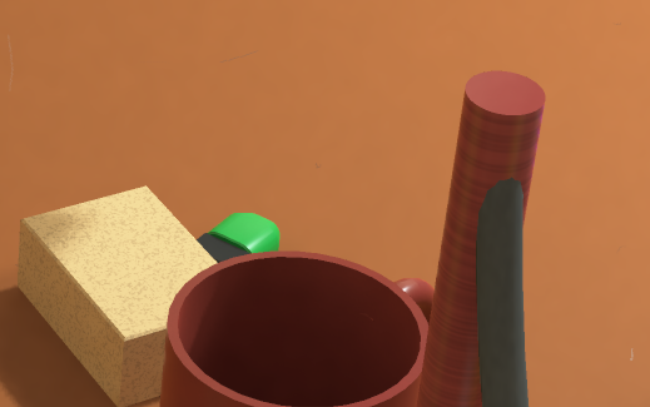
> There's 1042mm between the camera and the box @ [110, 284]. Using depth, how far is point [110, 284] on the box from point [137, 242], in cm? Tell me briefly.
Straight line: 3 cm.
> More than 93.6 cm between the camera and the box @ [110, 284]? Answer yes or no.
yes
